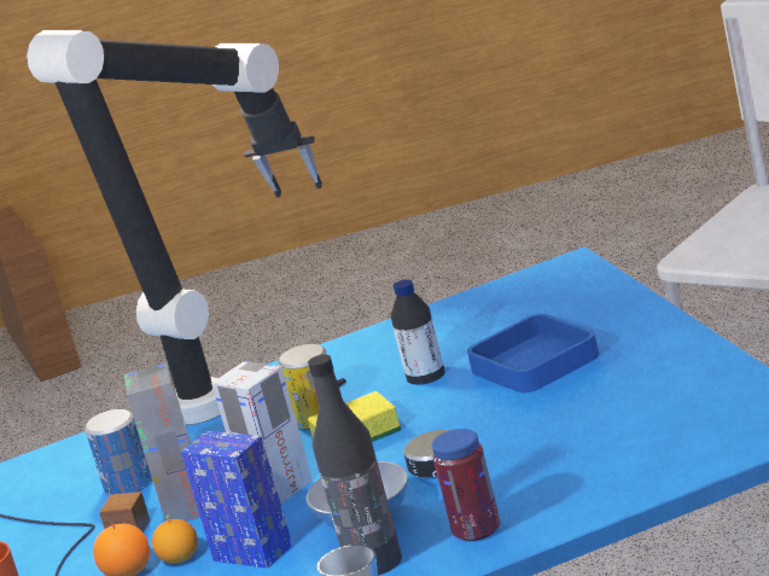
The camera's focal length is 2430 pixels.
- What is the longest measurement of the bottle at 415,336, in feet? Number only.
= 0.5
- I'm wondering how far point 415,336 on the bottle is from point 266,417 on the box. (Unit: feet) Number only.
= 1.2
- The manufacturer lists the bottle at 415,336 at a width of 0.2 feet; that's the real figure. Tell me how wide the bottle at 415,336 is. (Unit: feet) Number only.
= 0.2
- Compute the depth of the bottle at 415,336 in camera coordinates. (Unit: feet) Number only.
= 12.5
